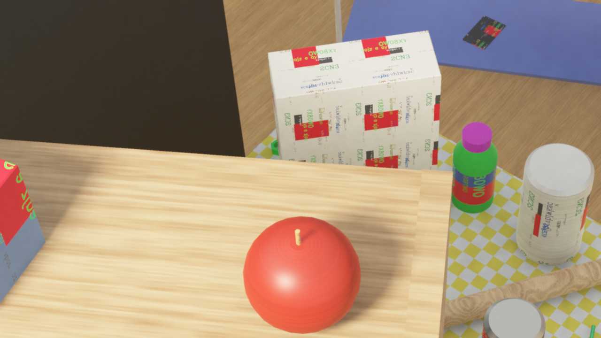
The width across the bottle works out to 4.4 cm.
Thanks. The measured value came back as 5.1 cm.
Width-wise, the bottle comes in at 5.1 cm.
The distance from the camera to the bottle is 149.3 cm.
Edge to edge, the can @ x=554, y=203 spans 7.5 cm.
